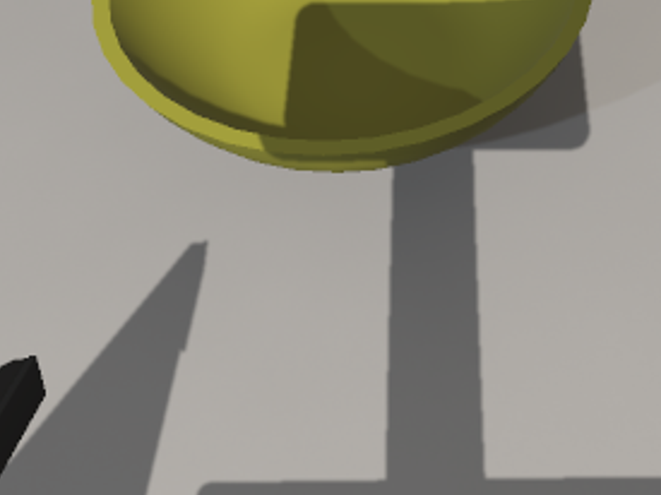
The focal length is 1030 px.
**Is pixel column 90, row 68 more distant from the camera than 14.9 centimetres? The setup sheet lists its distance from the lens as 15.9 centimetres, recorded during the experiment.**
yes

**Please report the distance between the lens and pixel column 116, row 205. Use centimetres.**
14.3 centimetres

